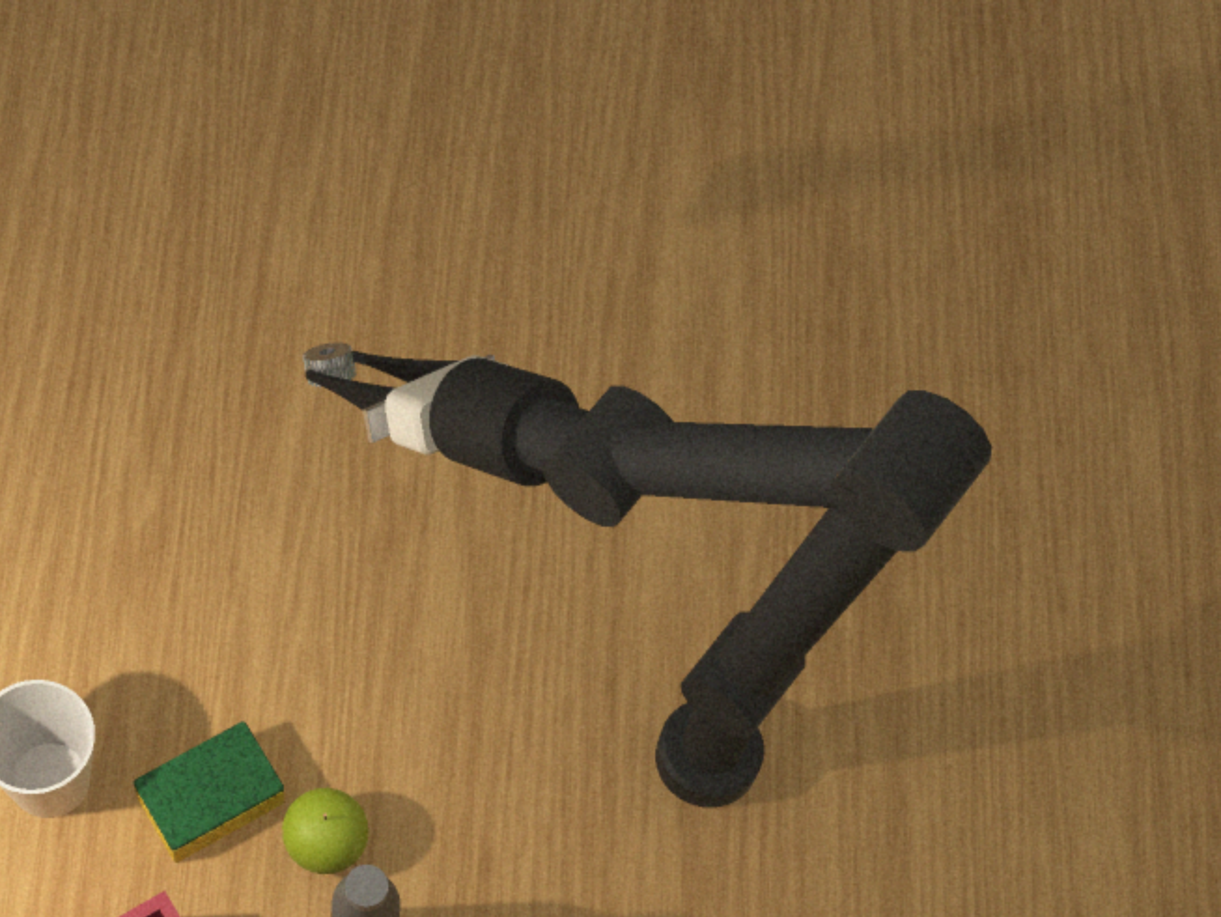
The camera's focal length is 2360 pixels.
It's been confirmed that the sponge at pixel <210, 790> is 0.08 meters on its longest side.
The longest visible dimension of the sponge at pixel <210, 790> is 0.08 meters.
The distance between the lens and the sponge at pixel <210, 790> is 1.45 meters.
